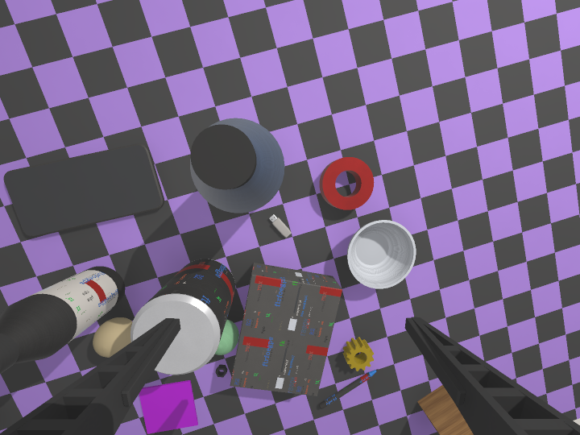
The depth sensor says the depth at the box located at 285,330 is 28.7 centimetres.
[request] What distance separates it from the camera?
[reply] 28.7 centimetres
